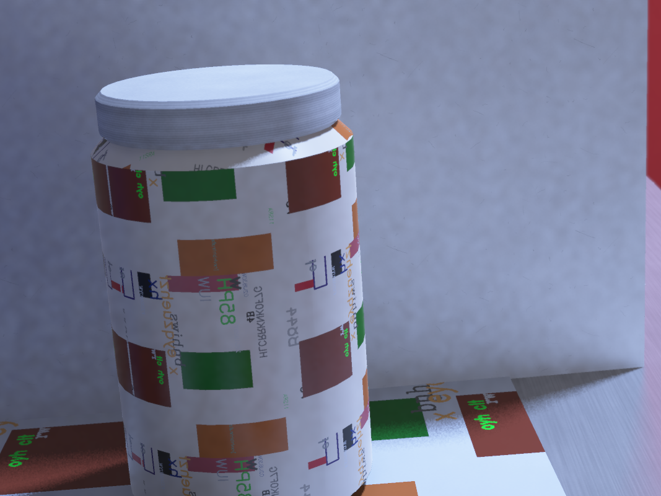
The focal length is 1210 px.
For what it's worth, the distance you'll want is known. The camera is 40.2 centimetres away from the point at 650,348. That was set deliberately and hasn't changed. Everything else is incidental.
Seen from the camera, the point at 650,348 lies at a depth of 40.2 centimetres.
